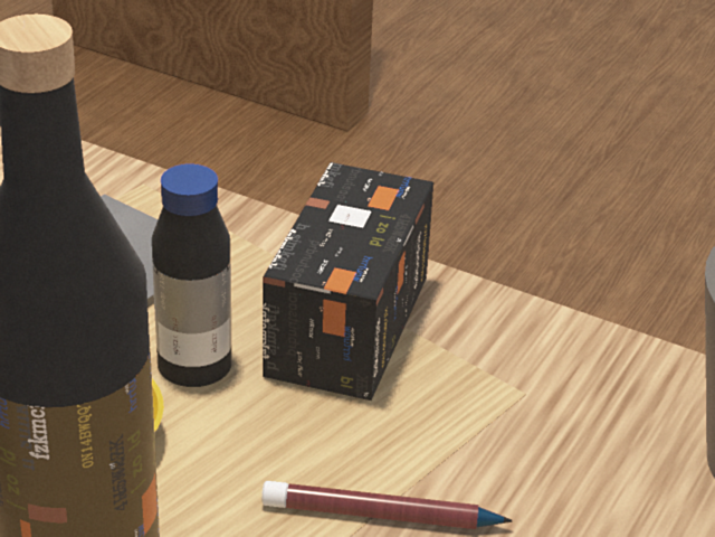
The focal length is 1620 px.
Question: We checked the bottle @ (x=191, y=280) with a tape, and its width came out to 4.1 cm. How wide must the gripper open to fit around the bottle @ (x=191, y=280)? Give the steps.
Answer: Physical span ≈ 4.1 cm, as given
There's nothing to calculate: the width is 4.1 cm.
